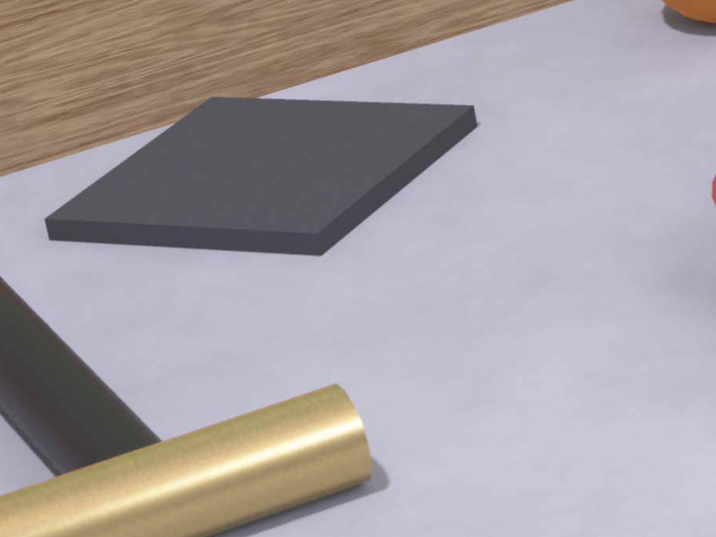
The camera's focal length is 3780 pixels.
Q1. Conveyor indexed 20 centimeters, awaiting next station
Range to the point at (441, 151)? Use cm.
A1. About 117.5 centimeters.

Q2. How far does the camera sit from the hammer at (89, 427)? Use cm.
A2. About 97.3 centimeters.

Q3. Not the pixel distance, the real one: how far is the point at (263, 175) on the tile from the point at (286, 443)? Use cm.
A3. About 22.9 centimeters.

